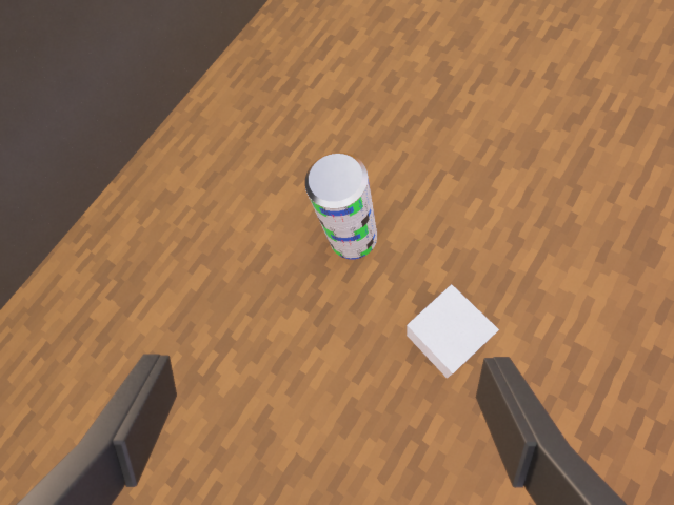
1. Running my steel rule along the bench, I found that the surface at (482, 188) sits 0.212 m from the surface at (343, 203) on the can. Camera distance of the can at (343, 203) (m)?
0.355 m
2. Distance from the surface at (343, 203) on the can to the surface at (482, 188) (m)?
0.212 m
